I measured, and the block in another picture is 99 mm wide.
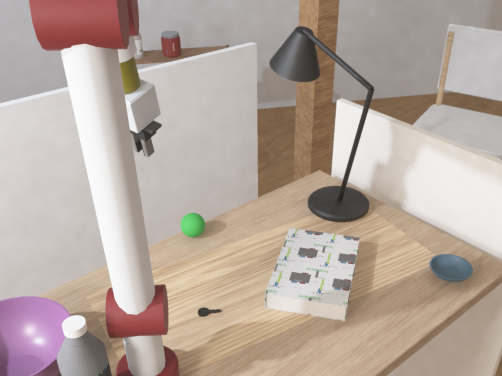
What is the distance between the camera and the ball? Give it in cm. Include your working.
Real size ≈ 5.2 cm
Opposite edges: (180, 225), (205, 225)
Size in the image = 205 - 180 = 25 px
Focal length ≈ 570 px
Distance = focal length * real size / size in the image = 570 * 5.2 / 25 = 118.6 cm
